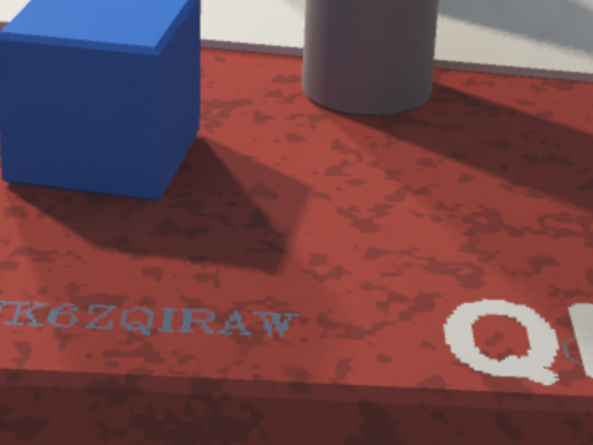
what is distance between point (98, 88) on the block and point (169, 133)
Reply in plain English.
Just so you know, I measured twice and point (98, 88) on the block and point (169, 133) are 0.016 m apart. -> 0.016 m, as you mentioned.
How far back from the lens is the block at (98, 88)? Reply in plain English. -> 0.258 m from the camera.
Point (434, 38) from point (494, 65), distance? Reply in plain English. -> 0.024 m
